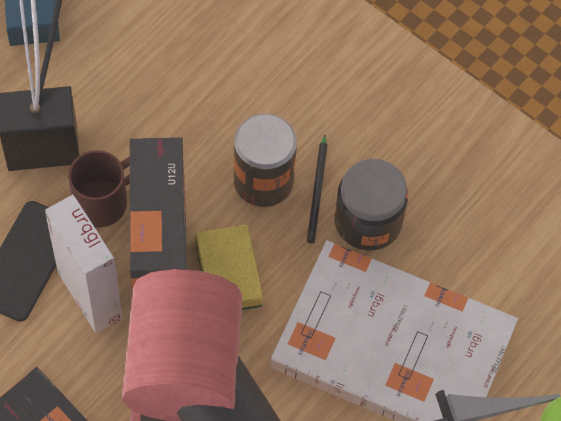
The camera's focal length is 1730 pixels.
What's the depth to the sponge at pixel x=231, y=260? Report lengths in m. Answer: 2.05 m
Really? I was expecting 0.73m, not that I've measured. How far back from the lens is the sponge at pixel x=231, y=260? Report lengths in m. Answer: 2.05 m
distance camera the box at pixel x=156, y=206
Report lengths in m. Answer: 1.89 m
